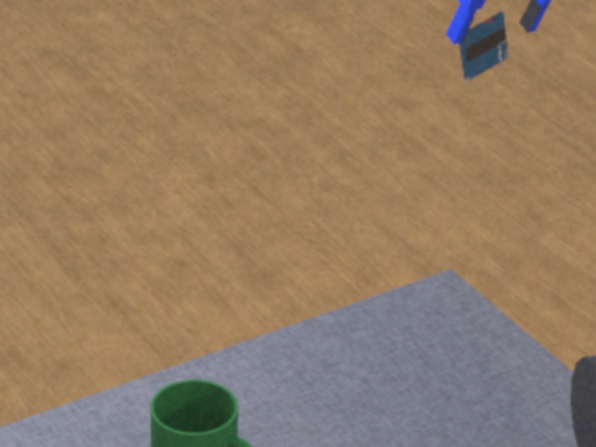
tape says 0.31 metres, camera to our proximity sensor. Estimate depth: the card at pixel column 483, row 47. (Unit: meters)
2.06
